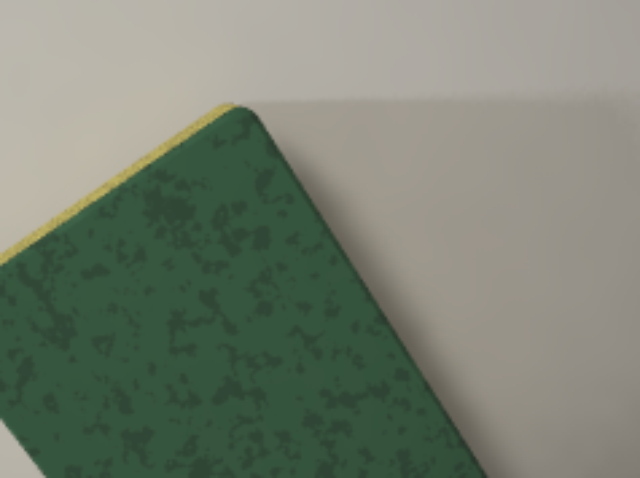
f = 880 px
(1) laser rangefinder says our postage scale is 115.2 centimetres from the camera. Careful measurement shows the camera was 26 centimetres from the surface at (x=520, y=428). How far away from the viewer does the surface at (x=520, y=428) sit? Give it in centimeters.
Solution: 26
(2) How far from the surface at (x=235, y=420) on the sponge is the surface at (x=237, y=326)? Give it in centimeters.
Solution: 2.2
